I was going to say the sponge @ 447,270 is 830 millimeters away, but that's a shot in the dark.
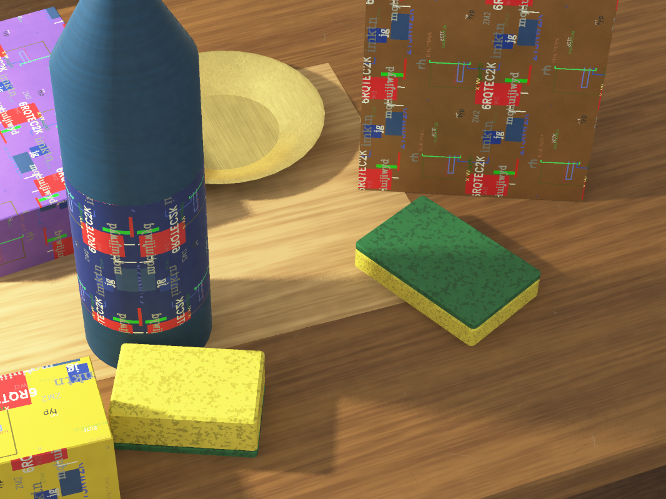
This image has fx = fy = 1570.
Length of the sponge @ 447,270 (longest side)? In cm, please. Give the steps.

Distance from the camera ≈ 110.2 cm
Edges: (382, 223), (512, 314)
Apparent span = √((512 − 382)² + (314 − 223)²) = 159 px
True span = distance from the camera × apparent span / focal length = 110.2 × 159 / 1570 = 11.2 cm
